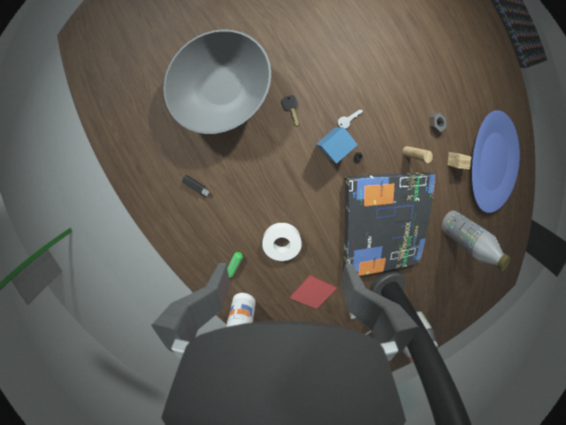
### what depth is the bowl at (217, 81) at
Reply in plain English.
Depth: 27.8 centimetres.

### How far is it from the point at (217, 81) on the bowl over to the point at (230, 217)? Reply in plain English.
Just about 23.9 centimetres.

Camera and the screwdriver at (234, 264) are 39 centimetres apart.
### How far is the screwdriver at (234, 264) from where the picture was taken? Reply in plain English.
No need to estimate: it's 39 centimetres.

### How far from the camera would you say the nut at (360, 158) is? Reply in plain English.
The camera is 32.8 centimetres from the nut at (360, 158).

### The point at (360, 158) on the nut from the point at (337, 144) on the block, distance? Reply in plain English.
Straight line: 7.3 centimetres.

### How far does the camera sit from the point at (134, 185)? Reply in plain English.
That's 34.3 centimetres.

